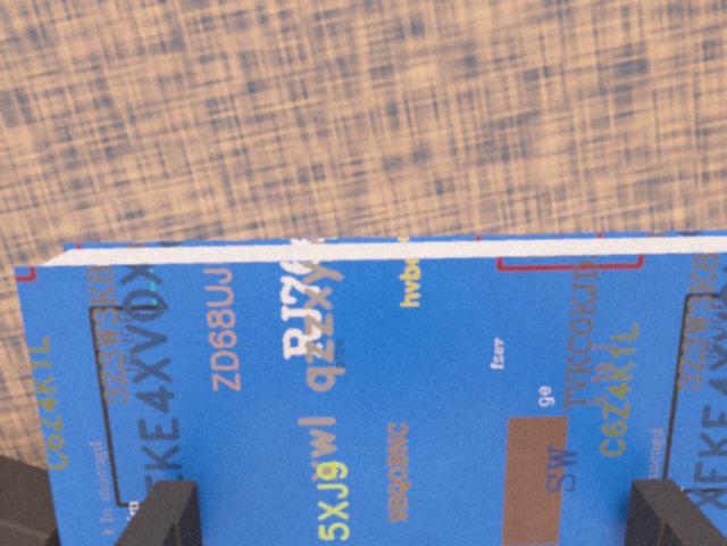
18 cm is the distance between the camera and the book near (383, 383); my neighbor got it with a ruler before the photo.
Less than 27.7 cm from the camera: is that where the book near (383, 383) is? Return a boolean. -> True
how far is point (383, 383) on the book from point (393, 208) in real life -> 5.6 cm.
